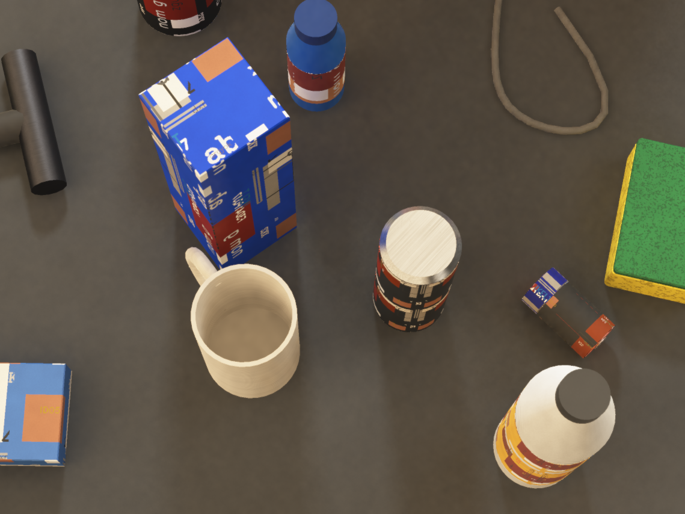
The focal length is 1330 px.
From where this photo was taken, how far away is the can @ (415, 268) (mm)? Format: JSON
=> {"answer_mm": 843}
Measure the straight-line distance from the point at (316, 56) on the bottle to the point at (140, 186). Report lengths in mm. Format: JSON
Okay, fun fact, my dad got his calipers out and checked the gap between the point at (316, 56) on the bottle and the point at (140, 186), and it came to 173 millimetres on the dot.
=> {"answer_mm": 173}
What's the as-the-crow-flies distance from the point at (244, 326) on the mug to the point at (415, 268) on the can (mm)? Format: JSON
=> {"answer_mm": 175}
